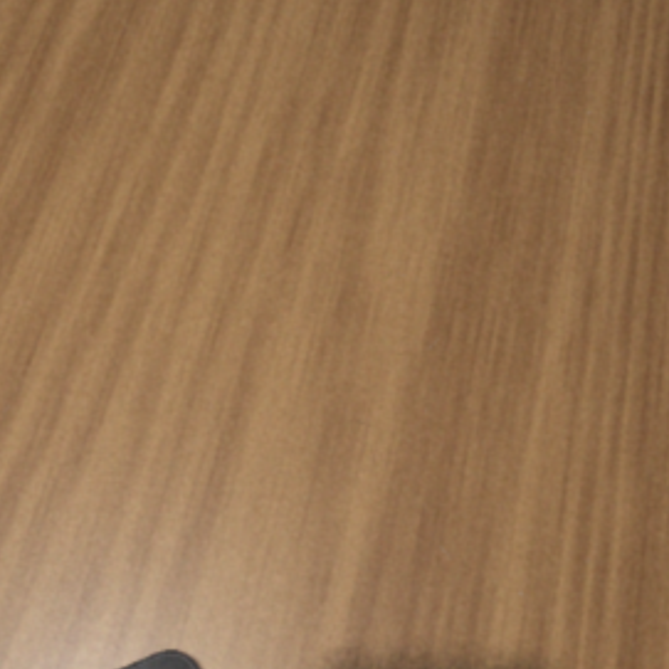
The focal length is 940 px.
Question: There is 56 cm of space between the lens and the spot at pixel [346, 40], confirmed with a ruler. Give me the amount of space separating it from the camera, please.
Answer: 56 cm

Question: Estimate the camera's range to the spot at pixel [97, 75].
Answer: 52.7 cm

